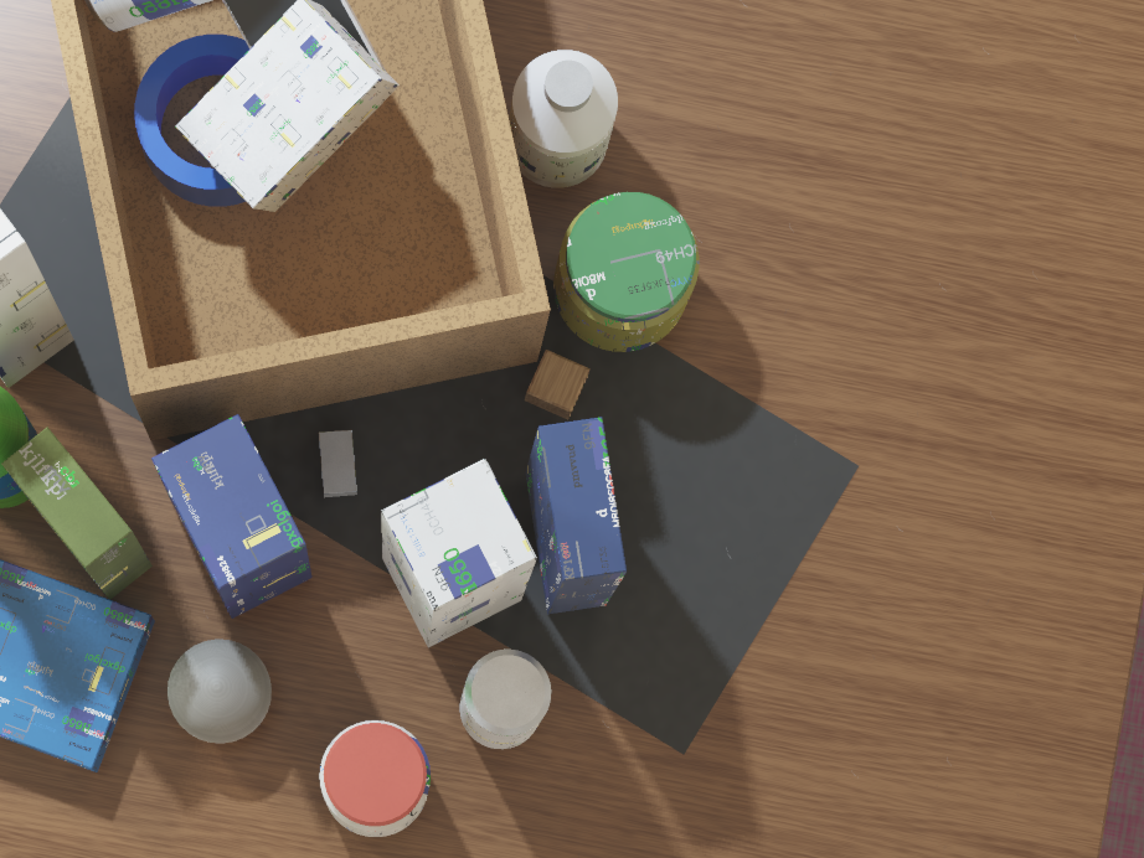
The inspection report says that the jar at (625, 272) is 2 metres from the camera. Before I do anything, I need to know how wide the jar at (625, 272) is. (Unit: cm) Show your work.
Depth ≈ 200.0 cm (given)
Opposite edges: (561, 246), (689, 297)
Apparent size = √((689 − 561)² + (297 − 246)²) = 138 px
Focal length ≈ 3220 px
Physical size = depth × apparent size ÷ focal length = 200.0 × 138 ÷ 3220 = 8.6 cm
